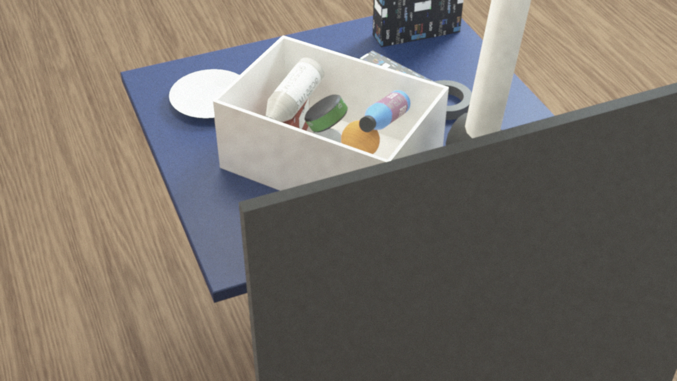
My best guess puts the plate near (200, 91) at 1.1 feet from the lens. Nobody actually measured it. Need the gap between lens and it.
about 7 feet
